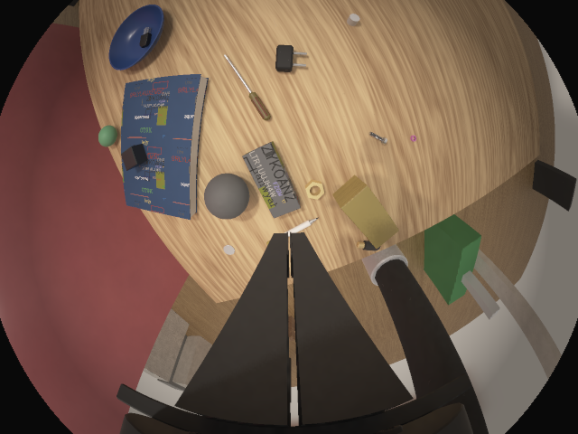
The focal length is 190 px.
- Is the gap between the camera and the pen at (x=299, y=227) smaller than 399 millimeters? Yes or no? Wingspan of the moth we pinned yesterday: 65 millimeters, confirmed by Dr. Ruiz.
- yes
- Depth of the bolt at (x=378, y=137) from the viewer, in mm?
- 247 millimeters
